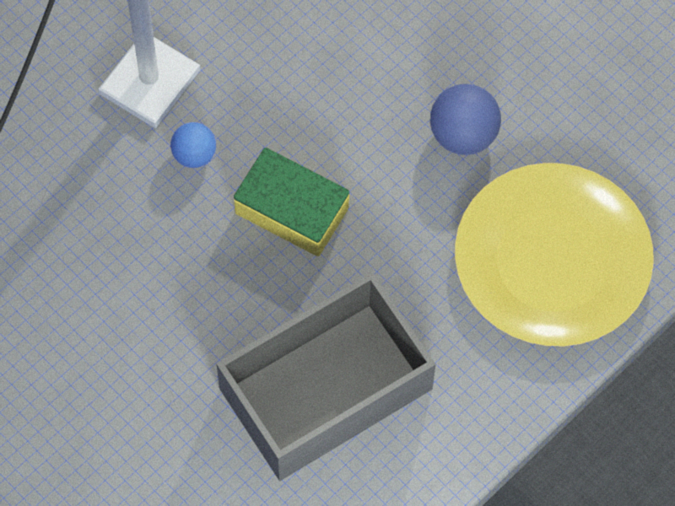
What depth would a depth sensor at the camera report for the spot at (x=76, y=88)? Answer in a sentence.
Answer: The distance from the camera to the spot at (x=76, y=88) is 2.32 metres.
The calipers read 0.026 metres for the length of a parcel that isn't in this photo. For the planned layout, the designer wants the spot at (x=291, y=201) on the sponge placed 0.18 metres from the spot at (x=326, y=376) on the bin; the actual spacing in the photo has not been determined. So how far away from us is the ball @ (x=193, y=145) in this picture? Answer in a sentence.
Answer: The camera is separated from the ball @ (x=193, y=145) by 2.25 metres.
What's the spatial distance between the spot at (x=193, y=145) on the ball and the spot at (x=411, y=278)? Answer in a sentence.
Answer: The distance from the spot at (x=193, y=145) on the ball to the spot at (x=411, y=278) is 0.24 metres.
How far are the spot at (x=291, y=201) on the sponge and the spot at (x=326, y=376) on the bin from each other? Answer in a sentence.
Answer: In the real scene, the spot at (x=291, y=201) on the sponge and the spot at (x=326, y=376) on the bin are separated by 0.16 metres, point to point.
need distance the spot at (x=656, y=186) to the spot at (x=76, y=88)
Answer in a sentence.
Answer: Measured point to point, the spot at (x=656, y=186) and the spot at (x=76, y=88) are 0.56 metres apart.
